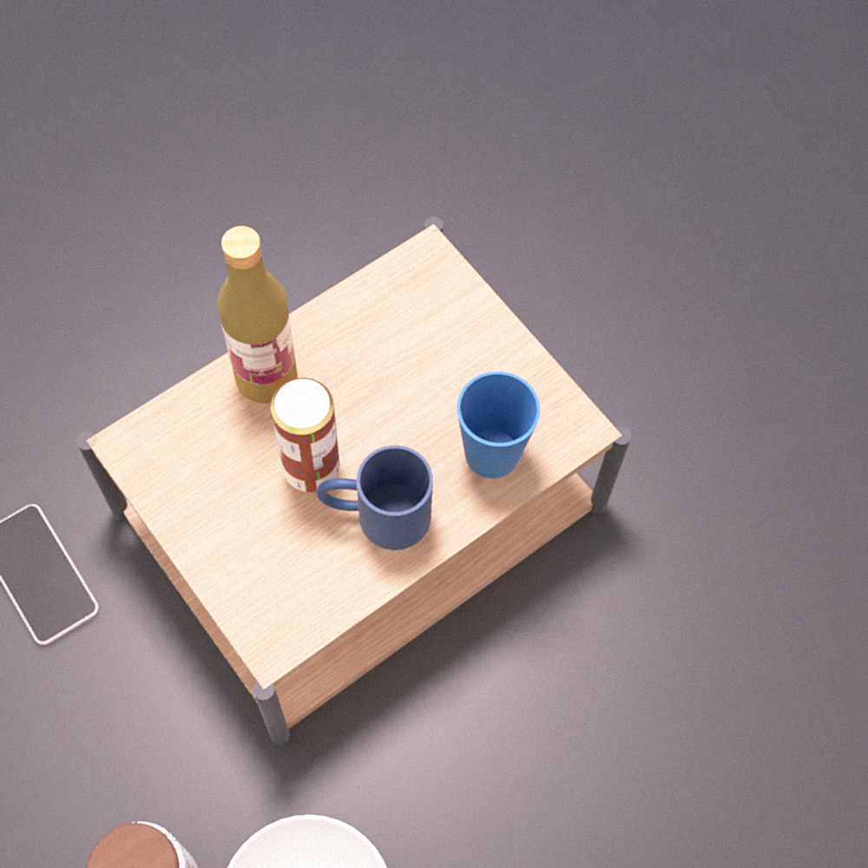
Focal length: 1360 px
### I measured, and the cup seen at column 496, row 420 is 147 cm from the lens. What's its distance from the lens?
147 cm

